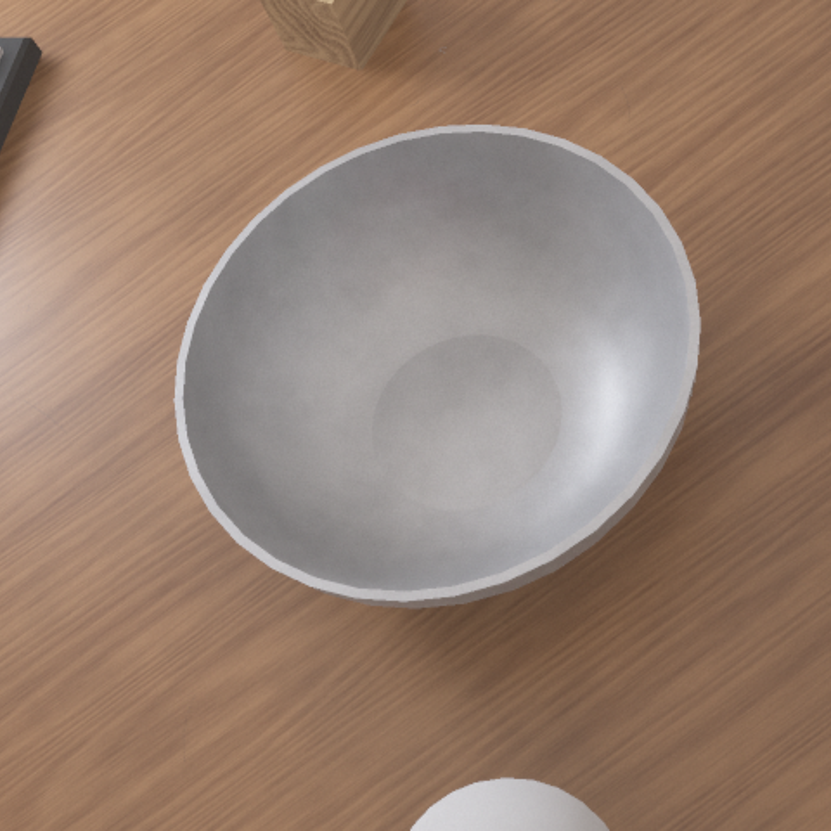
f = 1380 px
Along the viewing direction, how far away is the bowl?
approx. 48.7 cm
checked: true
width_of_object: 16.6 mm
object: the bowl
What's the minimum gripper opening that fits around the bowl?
I think there's been a mix-up: it looks like 16.6 cm, not 16.6 mm.
